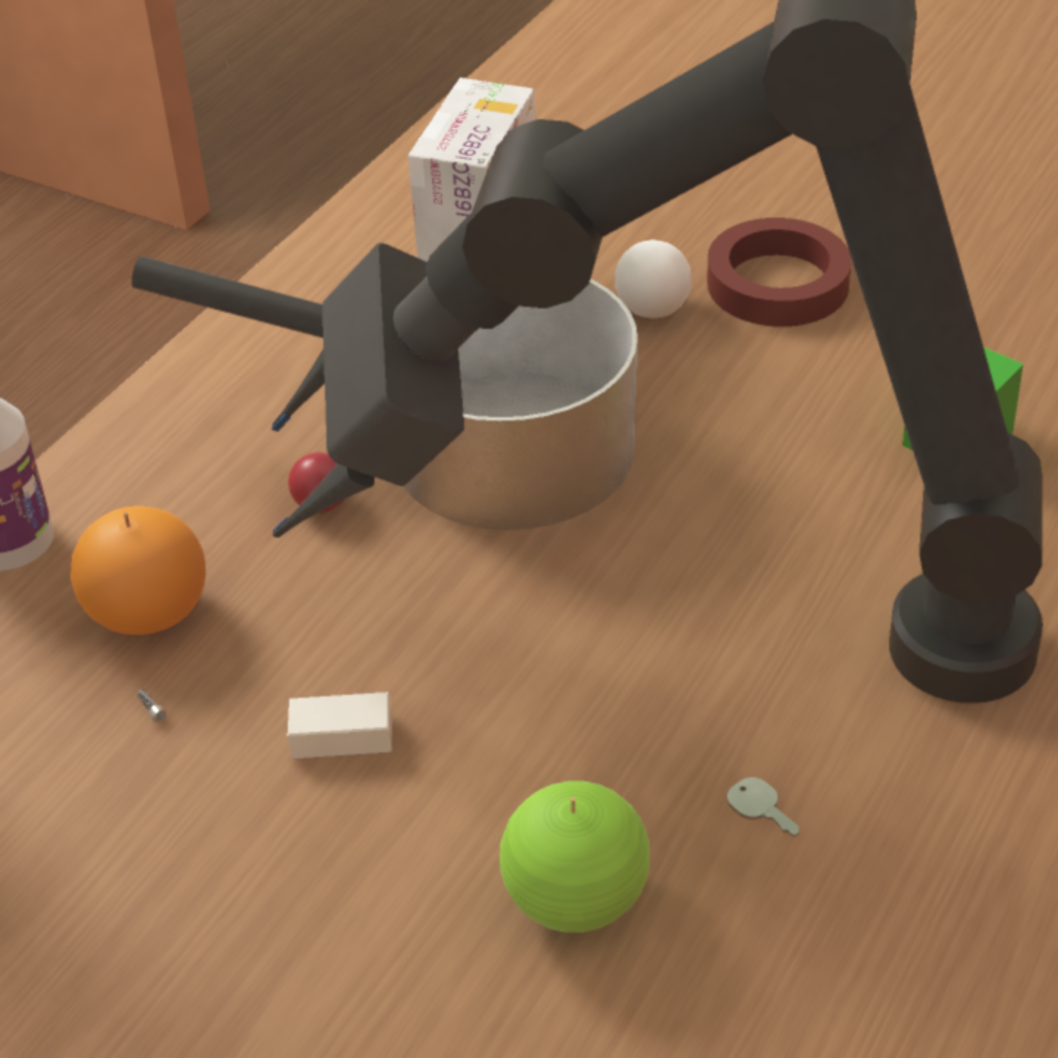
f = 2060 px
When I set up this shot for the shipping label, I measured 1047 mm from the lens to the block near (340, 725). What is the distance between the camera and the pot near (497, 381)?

1281 mm.

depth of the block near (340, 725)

1047 mm.

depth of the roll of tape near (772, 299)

1320 mm.

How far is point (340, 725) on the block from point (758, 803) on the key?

217 mm.

